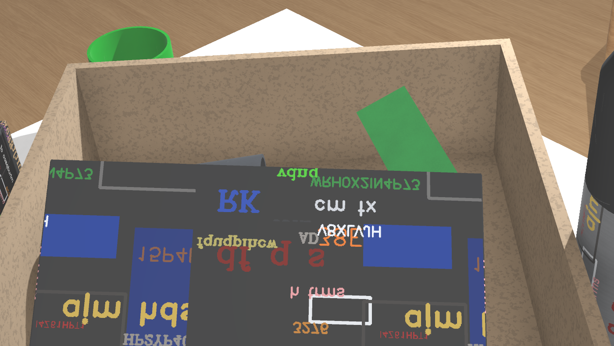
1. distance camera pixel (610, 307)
591 mm
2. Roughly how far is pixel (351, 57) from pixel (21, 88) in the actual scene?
1973 mm
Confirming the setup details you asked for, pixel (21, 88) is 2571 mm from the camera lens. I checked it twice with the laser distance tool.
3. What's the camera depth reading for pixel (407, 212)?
532 mm
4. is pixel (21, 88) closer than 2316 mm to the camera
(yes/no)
no
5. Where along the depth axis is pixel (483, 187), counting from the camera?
819 mm
